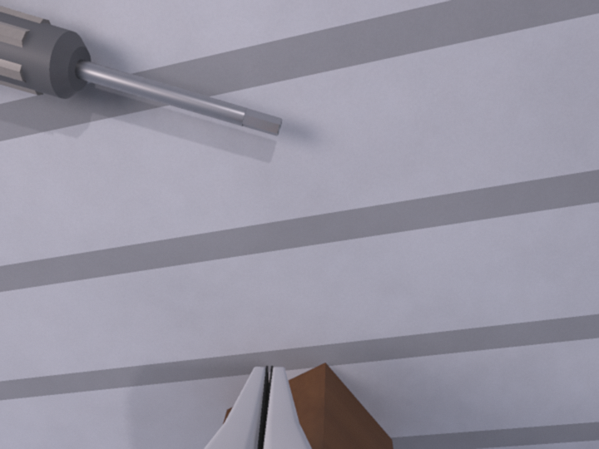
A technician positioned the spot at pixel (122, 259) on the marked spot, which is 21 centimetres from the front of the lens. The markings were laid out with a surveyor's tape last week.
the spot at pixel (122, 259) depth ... 21 centimetres
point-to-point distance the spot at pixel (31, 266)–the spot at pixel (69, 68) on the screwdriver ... 11.3 centimetres
